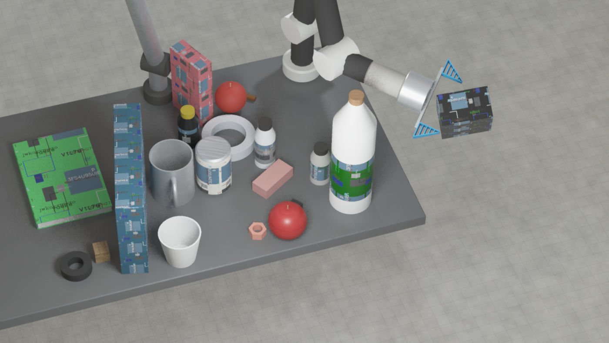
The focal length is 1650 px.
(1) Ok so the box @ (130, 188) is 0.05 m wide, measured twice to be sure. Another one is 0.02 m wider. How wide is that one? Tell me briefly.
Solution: Going by the figure you gave, it's 0.07 m.
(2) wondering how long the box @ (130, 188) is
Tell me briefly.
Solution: 0.29 m.
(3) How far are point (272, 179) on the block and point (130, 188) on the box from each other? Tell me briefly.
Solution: I get 0.31 m.
